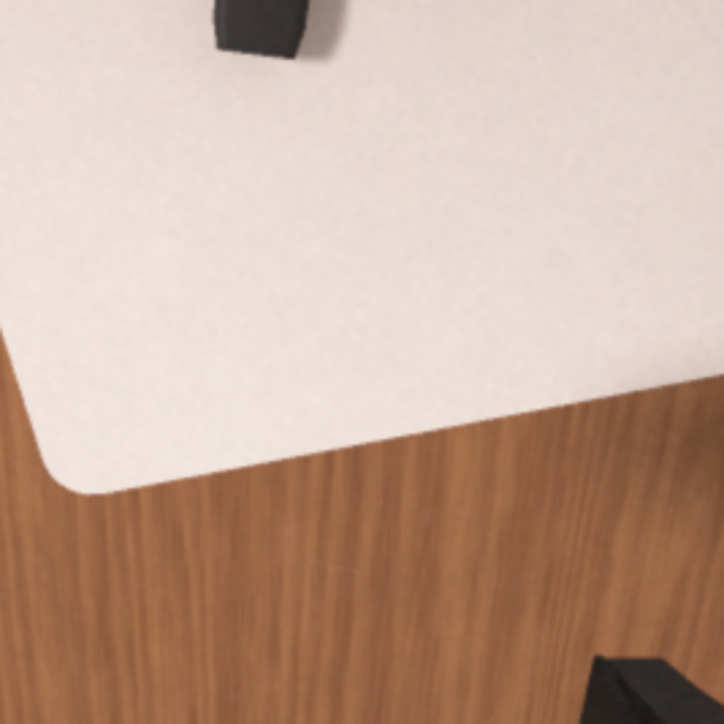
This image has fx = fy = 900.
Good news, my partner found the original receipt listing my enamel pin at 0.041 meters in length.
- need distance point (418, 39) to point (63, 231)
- approximately 0.086 meters
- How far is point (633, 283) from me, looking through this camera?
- approximately 0.224 meters
